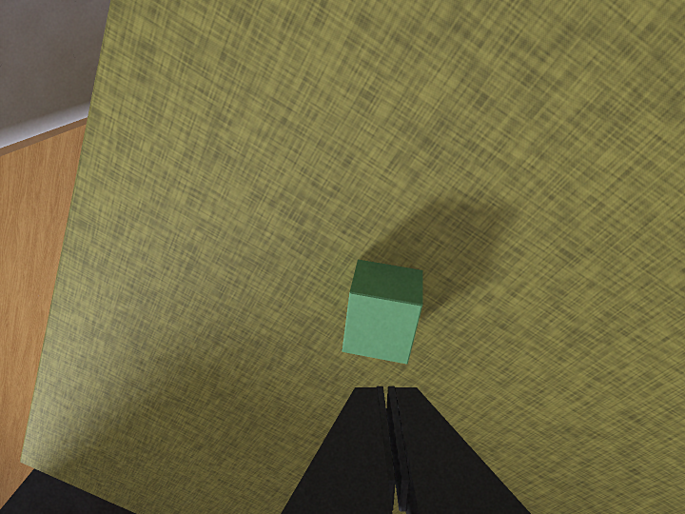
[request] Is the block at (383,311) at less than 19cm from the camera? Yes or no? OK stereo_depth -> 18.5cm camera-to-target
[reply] Yes
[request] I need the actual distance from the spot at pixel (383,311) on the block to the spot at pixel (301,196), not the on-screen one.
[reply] 6.5cm
